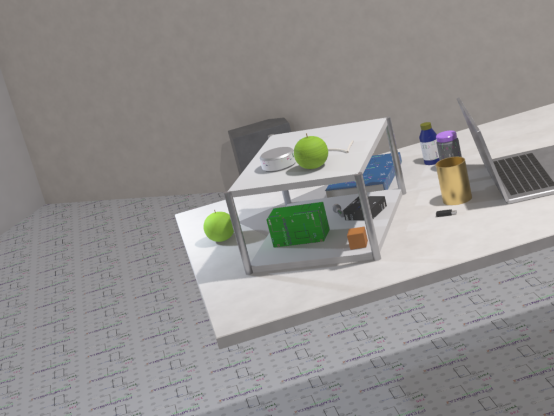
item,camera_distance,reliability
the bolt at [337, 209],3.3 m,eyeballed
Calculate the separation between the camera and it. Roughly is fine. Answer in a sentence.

Relative to the camera, the bolt at [337, 209] sits at a depth of 2.8 m.

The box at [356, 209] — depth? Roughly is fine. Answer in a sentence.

Relative to the camera, the box at [356, 209] sits at a depth of 2.7 m.

